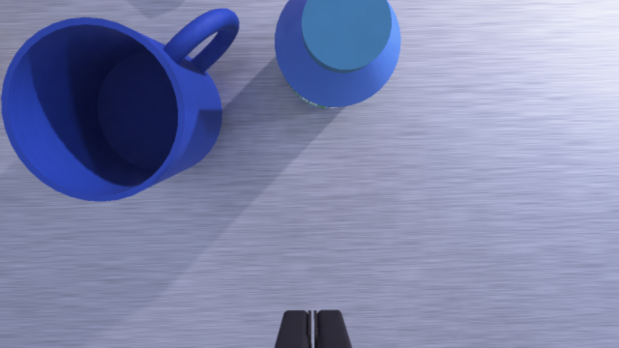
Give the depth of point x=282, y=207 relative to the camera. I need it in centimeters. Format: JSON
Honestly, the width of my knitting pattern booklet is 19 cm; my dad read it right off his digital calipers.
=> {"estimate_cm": 27.7}
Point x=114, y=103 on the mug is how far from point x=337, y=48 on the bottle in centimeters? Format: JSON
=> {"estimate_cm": 18.2}
